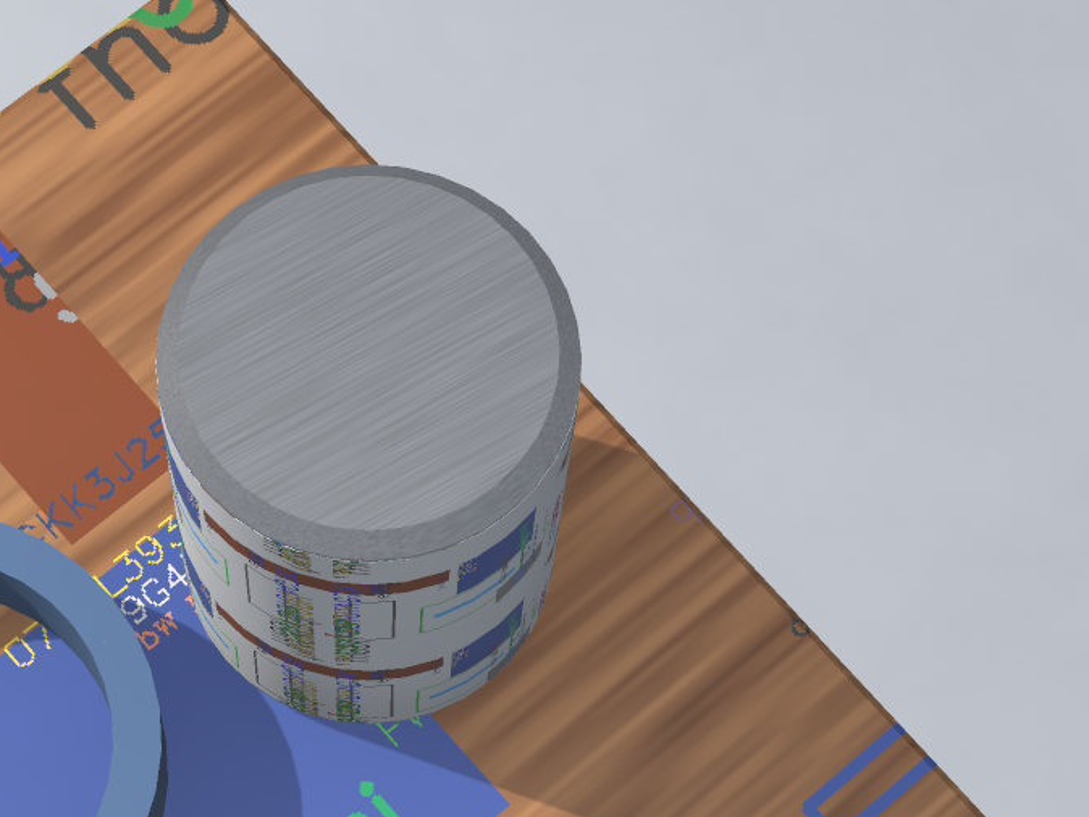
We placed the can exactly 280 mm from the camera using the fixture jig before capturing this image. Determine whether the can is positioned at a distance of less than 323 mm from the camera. yes
